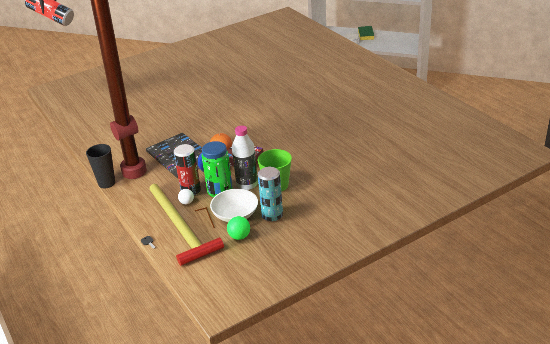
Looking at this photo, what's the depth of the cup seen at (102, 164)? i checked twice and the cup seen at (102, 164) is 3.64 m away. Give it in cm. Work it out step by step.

Depth ≈ 364.0 cm, as given
So the depth is 364.0 cm.
